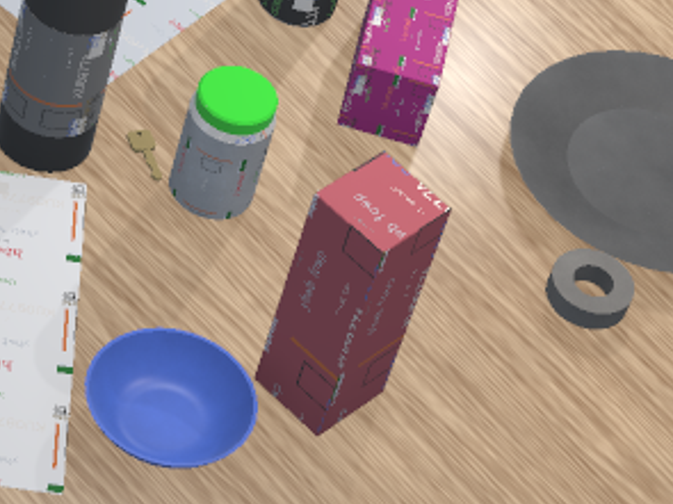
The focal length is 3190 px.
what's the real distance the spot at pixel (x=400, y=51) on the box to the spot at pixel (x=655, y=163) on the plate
0.24 m

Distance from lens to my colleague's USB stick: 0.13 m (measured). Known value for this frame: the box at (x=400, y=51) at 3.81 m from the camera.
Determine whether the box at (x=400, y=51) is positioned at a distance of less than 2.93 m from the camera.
no

